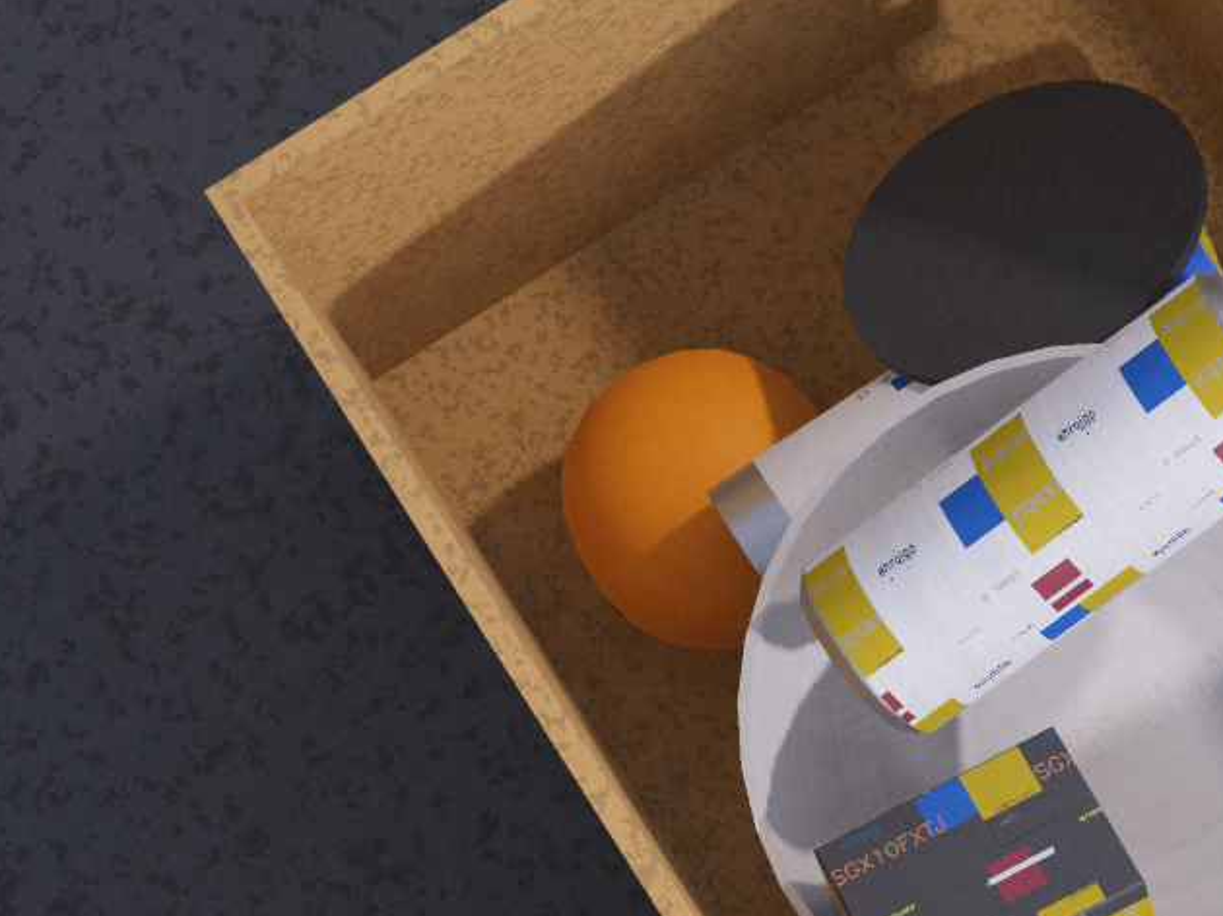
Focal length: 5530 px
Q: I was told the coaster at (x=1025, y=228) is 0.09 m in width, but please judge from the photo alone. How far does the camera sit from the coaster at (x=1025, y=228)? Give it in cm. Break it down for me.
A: Physical span ≈ 10.4 cm
Edge pixels: (842, 271), (1205, 179)
Apparent span = √((1205 − 842)² + (271 − 179)²) = 374 px
Depth = focal length × physical span ÷ apparent span = 5530 × 10.4 ÷ 374 = 153.8 cm
